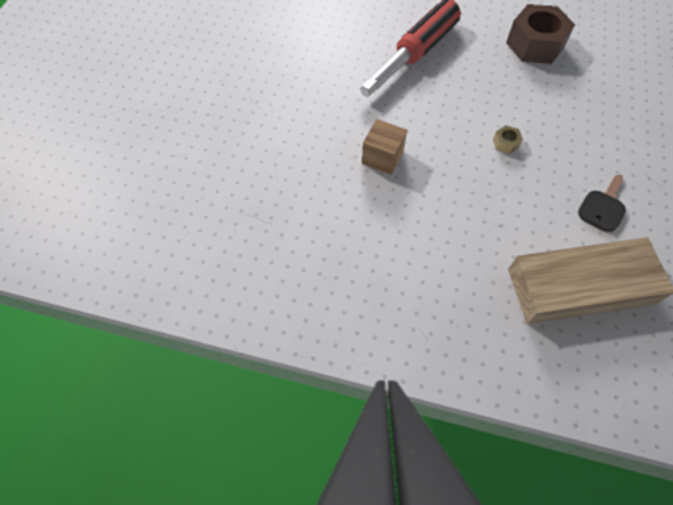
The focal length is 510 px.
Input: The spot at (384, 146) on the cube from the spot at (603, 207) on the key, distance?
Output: 142 millimeters
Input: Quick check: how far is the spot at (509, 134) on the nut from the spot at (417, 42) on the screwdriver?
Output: 94 millimeters
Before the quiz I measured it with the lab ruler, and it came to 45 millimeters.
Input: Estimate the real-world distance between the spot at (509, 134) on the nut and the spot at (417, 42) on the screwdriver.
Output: 45 millimeters
